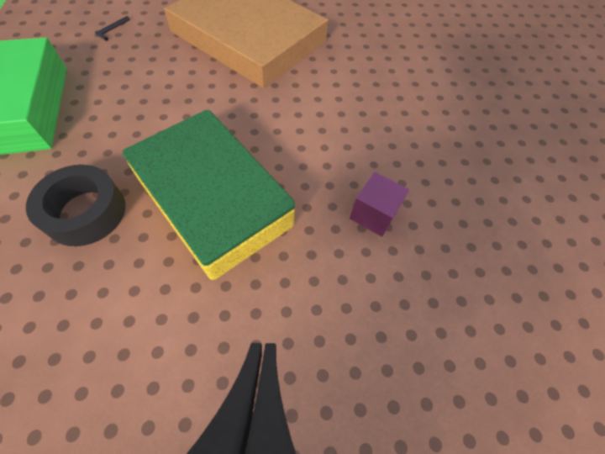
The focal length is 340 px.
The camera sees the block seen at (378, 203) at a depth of 8.3 in.
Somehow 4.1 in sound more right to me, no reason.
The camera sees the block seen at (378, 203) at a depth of 8.3 in.
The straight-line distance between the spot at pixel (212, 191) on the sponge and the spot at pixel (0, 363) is 5.7 in.
